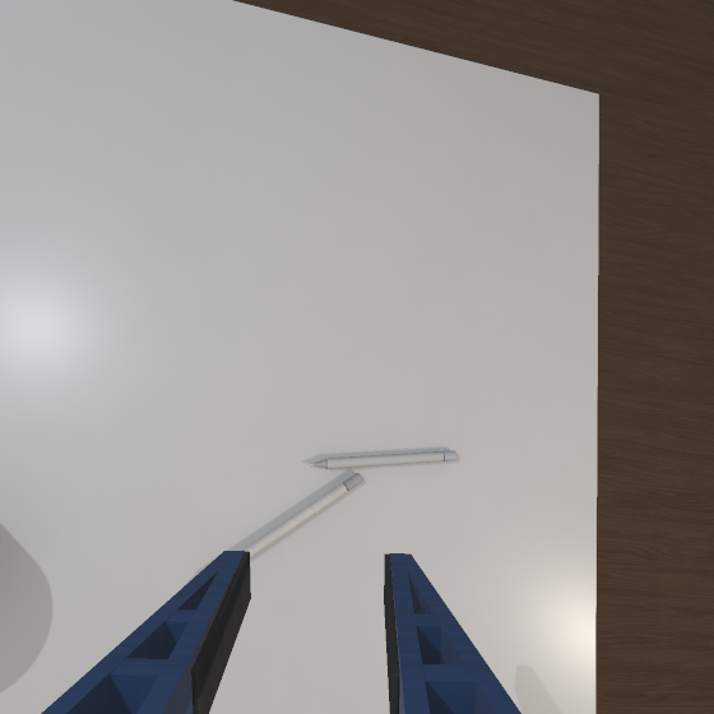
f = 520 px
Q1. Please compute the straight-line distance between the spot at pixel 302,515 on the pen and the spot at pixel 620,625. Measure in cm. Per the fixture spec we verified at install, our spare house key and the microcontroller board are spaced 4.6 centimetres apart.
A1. 113

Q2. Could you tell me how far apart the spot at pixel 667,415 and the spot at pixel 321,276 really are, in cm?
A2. 120.2

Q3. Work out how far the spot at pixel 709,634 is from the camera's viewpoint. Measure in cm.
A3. 119.7

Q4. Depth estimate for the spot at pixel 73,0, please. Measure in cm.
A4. 38

